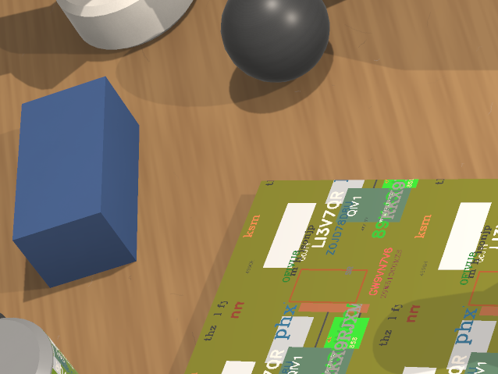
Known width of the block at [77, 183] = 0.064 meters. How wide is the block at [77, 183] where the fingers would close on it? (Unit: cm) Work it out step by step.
Real span ≈ 6.4 cm (given)
Answer: 6.4 cm
